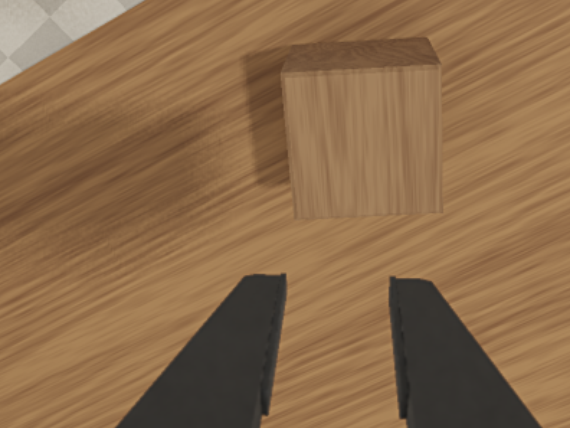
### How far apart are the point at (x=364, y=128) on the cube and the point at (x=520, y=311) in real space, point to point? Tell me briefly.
Just about 4.8 in.

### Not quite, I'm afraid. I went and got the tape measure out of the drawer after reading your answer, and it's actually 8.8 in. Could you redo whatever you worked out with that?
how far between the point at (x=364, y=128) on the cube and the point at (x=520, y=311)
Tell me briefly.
It comes to 8.8 in.

